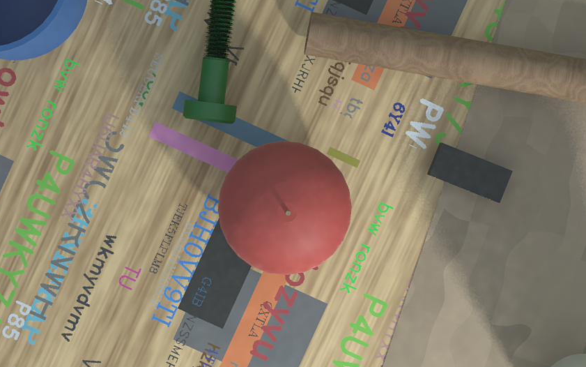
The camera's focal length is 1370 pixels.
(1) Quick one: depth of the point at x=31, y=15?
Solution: Relative to the camera, the point at x=31, y=15 sits at a depth of 0.795 metres.
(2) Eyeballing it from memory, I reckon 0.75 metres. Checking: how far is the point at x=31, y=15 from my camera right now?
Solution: Along the camera's viewing axis, the point at x=31, y=15 is 0.795 metres out.
